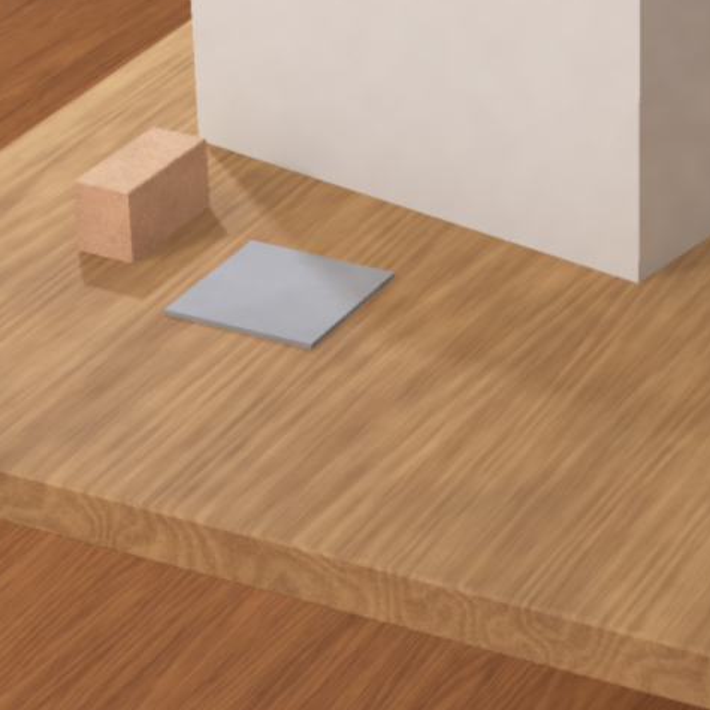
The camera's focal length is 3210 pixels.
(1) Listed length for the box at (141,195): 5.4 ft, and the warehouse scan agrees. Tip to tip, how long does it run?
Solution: I think there's been a mix-up: it looks like 0.3 ft, not 5.4 ft.
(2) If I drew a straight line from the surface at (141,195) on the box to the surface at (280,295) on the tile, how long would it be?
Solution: 0.3 ft
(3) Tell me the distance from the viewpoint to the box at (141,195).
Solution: 5.5 ft
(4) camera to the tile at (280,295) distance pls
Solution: 5.3 ft
